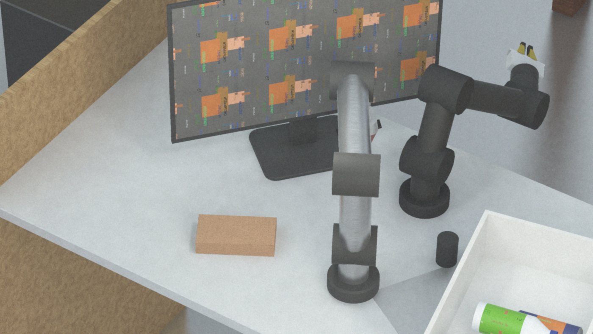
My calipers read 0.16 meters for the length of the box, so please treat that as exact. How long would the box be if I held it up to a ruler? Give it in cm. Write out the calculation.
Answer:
Physical size ≈ 16.0 cm (given)
No estimate is needed, so the answer is 16.0 cm.
